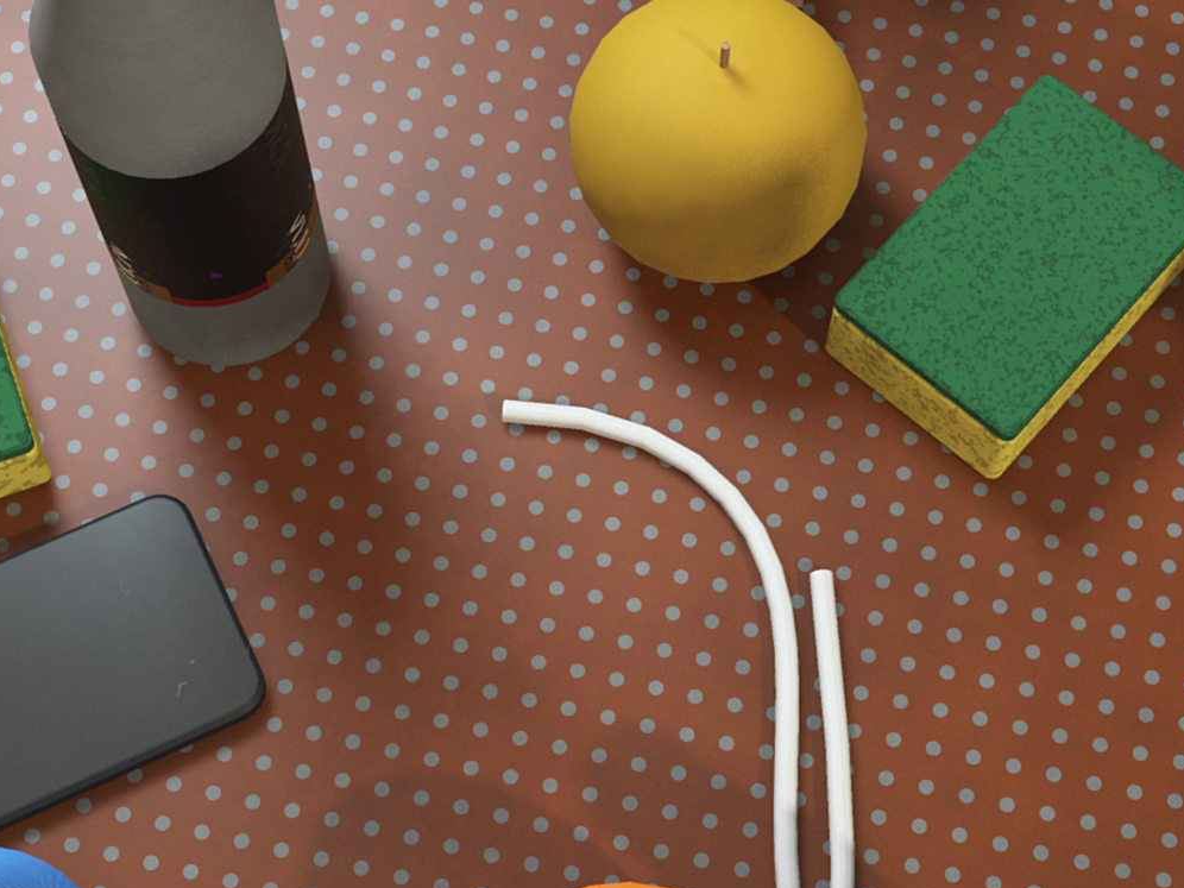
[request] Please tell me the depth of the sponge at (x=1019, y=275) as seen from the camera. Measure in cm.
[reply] It's about 70.1 cm away.
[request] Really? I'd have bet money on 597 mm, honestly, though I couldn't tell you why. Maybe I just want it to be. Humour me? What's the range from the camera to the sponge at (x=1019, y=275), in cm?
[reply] Roughly 70.1 cm.
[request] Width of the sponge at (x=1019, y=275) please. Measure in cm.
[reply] Close to 6.6 cm.
